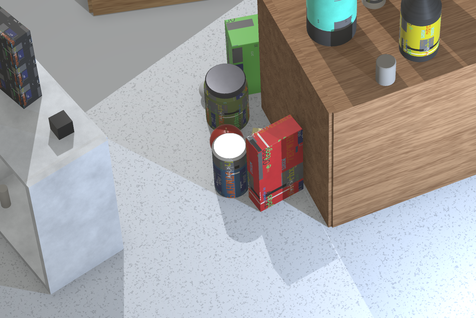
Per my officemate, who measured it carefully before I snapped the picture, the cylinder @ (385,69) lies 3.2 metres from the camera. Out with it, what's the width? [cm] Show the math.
Depth ≈ 320.0 cm, as given
Edge pixels: (375, 70), (395, 70)
Apparent span = 395 - 375 = 20 px
Focal length ≈ 1890 px
Physical span = depth * apparent span / focal length = 320.0 * 20 / 1890 = 3.4 cm
